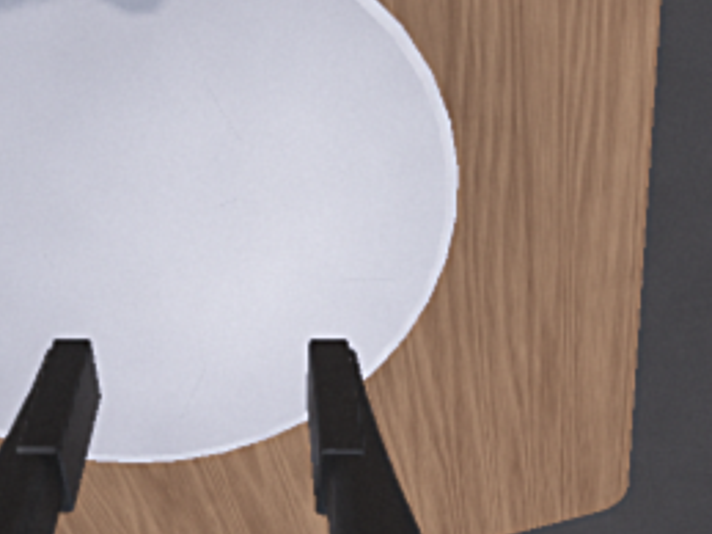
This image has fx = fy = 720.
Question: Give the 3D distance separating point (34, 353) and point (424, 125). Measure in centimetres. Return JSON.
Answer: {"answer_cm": 14.3}

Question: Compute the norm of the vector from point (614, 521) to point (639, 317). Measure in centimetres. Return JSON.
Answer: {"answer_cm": 13.6}

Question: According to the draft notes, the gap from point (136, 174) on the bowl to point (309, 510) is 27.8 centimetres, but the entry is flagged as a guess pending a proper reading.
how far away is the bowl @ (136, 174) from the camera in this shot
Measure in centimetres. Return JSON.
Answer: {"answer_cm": 21.6}

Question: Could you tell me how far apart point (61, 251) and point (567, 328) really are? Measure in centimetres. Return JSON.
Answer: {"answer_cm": 20}

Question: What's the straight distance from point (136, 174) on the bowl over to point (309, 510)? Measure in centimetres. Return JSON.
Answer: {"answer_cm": 18.9}

